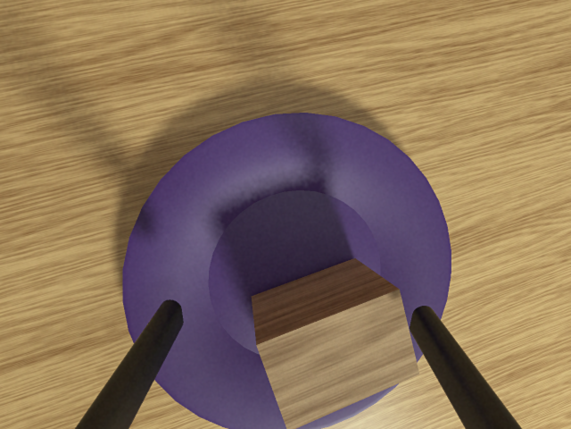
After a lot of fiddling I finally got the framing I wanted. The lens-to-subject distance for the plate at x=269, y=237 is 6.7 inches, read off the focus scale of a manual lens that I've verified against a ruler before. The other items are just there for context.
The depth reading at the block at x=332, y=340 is 5 inches.
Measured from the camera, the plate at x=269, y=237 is 6.7 inches away.
